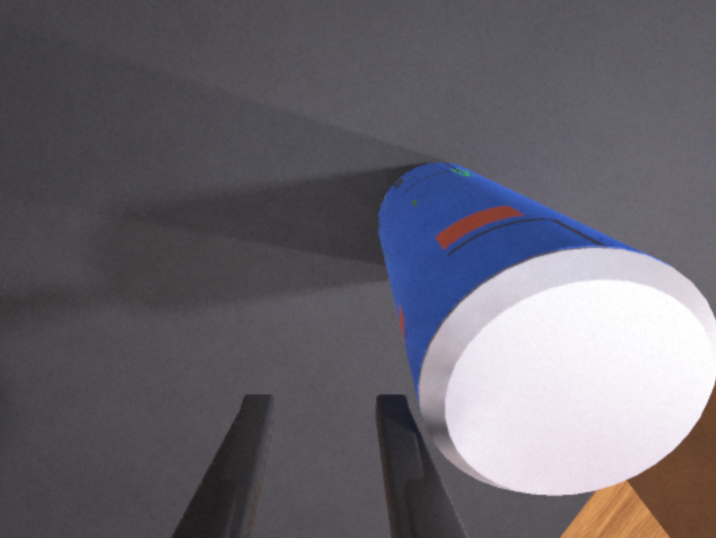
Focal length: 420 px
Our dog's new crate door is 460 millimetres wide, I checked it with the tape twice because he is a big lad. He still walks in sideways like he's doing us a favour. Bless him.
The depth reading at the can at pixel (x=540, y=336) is 70 millimetres.
